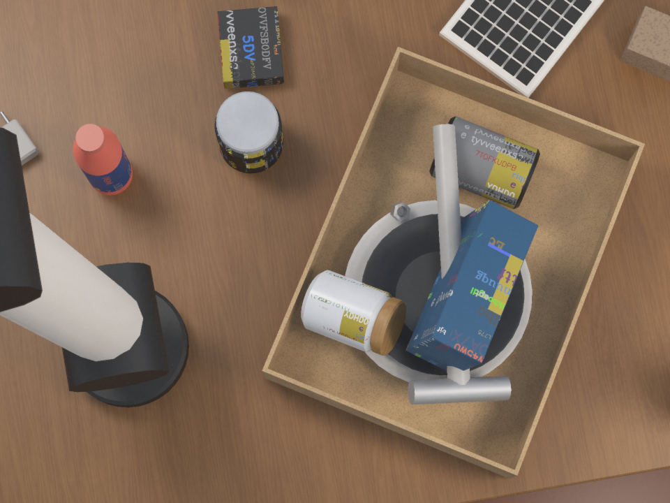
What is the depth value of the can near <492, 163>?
Approximately 1.81 m
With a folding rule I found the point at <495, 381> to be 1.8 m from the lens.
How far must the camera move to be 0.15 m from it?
1.65 m
